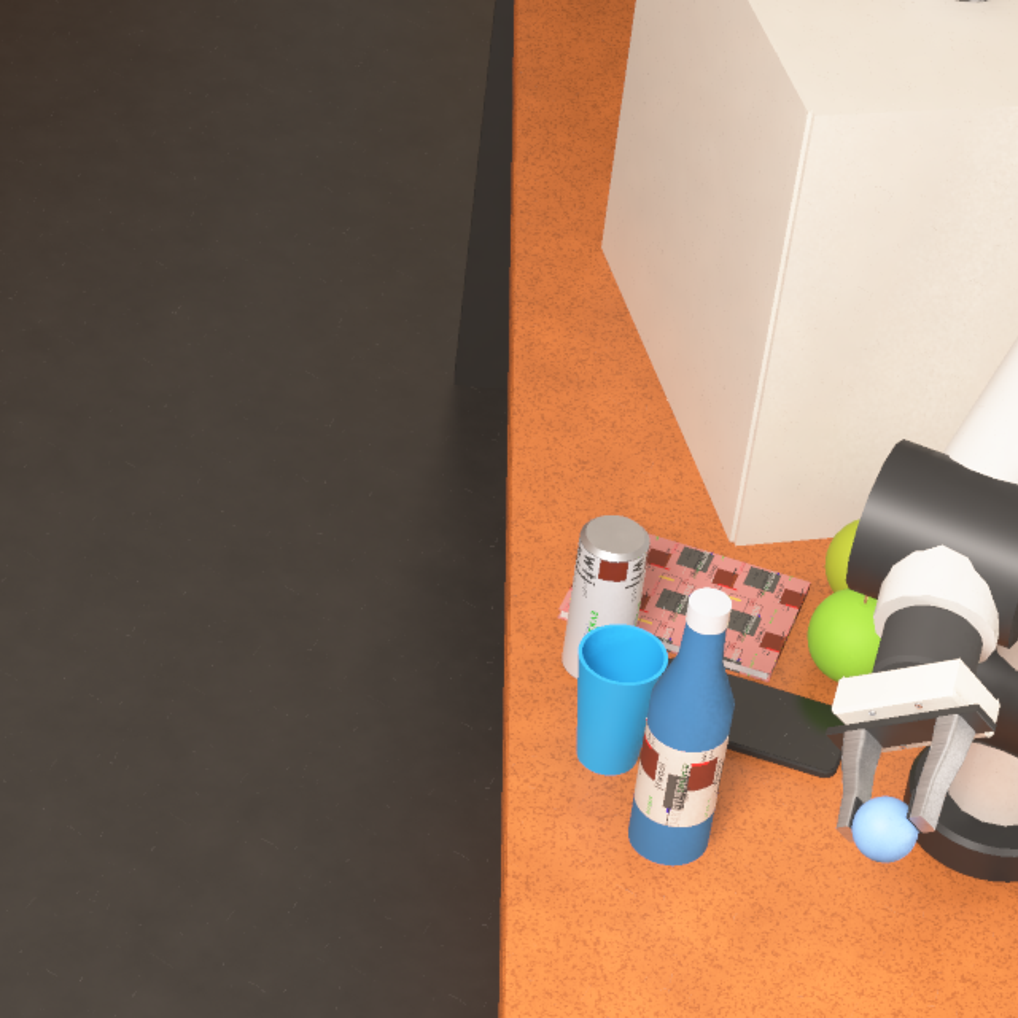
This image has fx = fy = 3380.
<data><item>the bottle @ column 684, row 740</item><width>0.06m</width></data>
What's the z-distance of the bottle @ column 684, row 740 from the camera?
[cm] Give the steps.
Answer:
Real size ≈ 6.0 cm (as stated)
Opposite edges: (646, 719), (728, 734)
Size in the image = √((728 − 646)² + (734 − 719)²) = 83 px
Distance from the camera = focal length × real size ÷ size in the image = 3380 × 6.0 ÷ 83 = 244.3 cm
